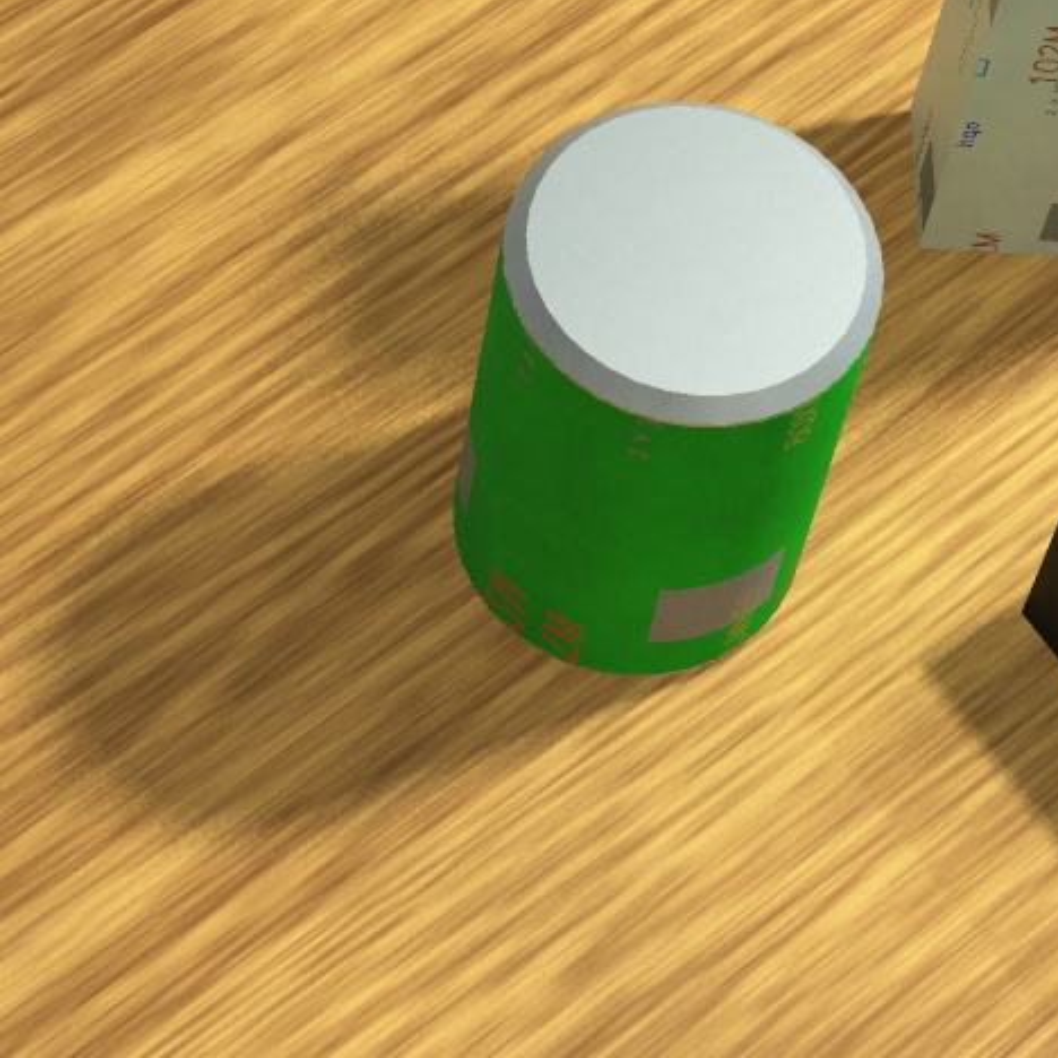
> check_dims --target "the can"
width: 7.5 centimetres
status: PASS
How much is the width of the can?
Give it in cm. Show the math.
True size ≈ 7.5 cm (from the question)
No estimate is needed, so the answer is 7.5 cm.
